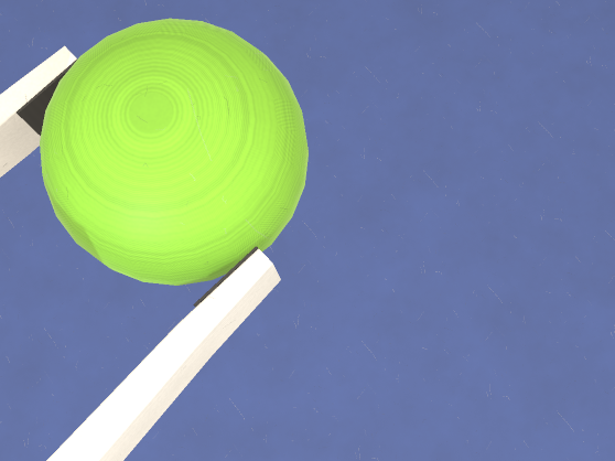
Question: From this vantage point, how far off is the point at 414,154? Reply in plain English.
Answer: Estimated at 119.3 cm.

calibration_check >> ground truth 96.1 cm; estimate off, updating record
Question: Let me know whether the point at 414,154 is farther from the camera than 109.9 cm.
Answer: No

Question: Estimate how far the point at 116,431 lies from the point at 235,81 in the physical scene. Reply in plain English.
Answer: 6.6 cm

